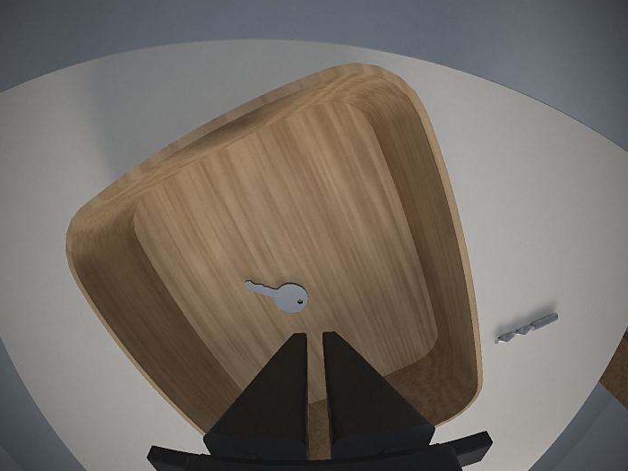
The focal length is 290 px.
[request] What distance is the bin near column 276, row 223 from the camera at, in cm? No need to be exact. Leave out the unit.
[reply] 19
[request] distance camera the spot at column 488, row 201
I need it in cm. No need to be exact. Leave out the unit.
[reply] 20
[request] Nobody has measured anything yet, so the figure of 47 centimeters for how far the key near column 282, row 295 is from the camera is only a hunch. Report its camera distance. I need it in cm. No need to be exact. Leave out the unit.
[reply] 20
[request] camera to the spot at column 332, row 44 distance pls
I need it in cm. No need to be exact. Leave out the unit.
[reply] 16
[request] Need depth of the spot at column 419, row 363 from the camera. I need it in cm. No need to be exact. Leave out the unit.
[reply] 23
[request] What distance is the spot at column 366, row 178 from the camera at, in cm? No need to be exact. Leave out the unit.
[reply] 18
